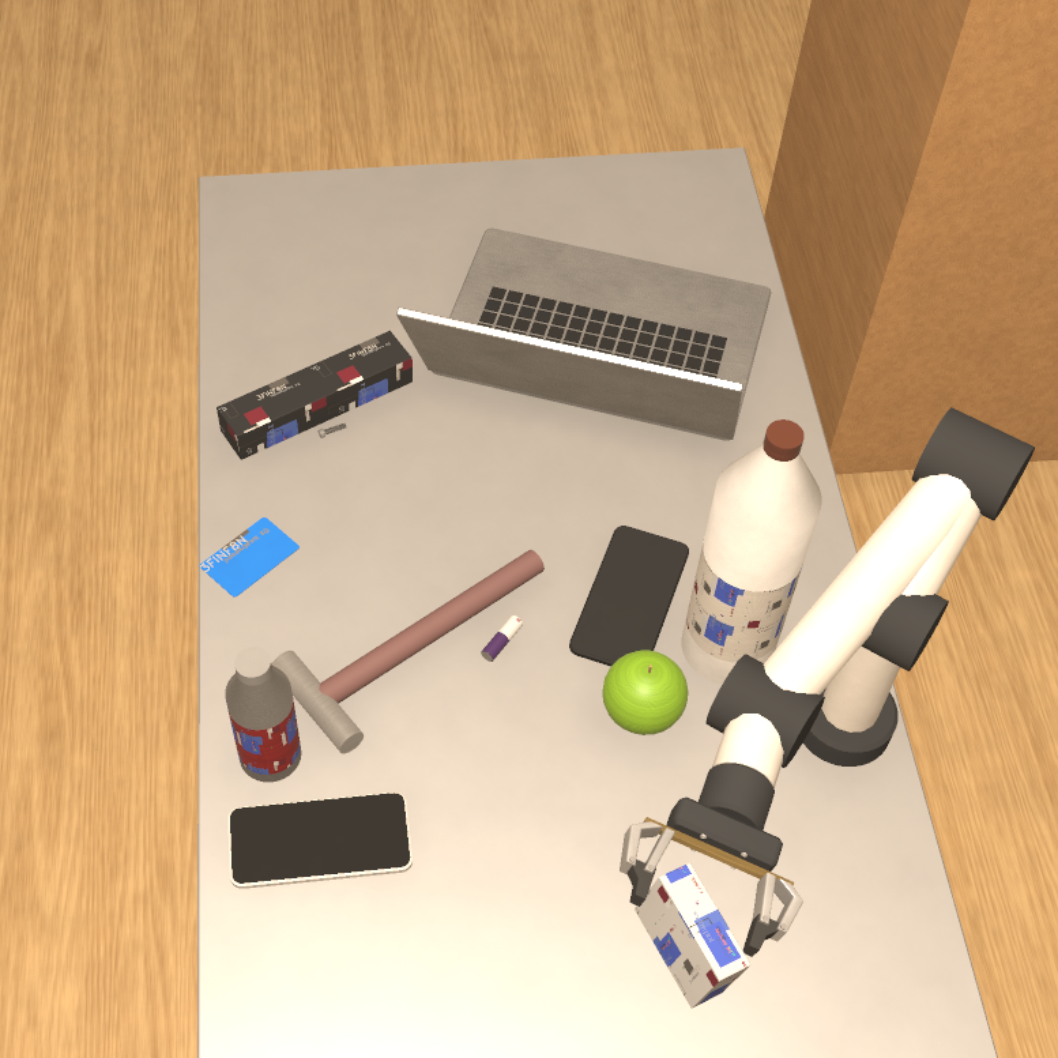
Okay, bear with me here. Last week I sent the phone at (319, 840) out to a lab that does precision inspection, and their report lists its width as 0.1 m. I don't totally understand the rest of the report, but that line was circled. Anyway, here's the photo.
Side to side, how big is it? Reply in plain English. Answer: 0.1 m wide.
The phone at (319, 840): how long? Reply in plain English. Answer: It's 0.21 m long.
